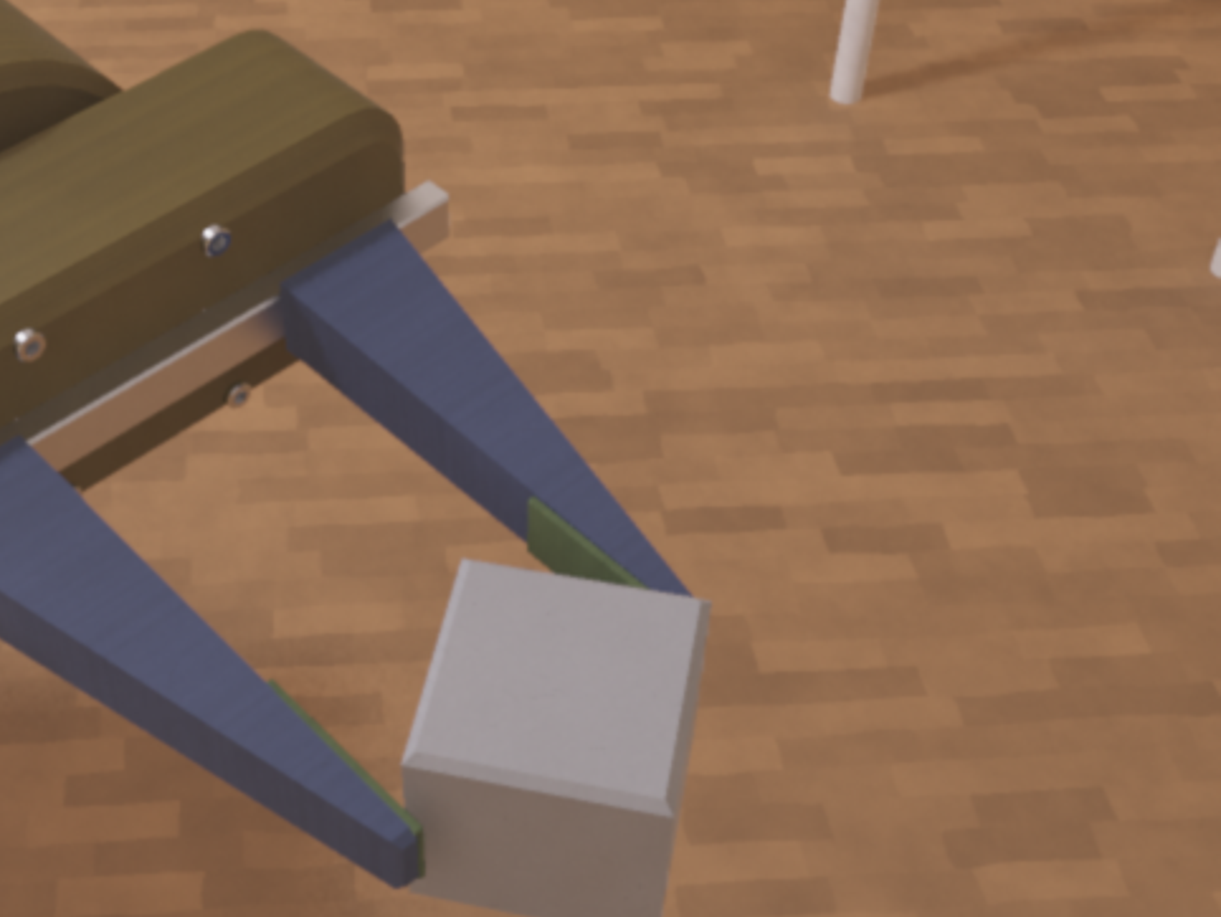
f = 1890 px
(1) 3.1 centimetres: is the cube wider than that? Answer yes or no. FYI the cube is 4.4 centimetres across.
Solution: yes
